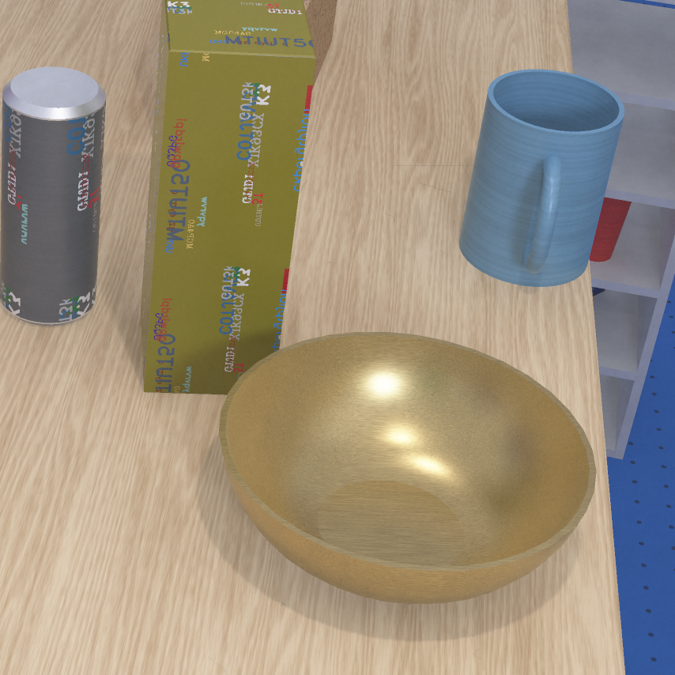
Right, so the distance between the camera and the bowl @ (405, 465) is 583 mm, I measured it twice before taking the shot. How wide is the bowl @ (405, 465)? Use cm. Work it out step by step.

Depth ≈ 58.3 cm (given)
Edges: (222, 450), (594, 487)
Size in pixels = √((594 − 222)² + (487 − 450)²) = 374 px
Focal length ≈ 1760 px
Physical size = depth × size in pixels / focal length = 58.3 × 374 / 1760 = 12.4 cm
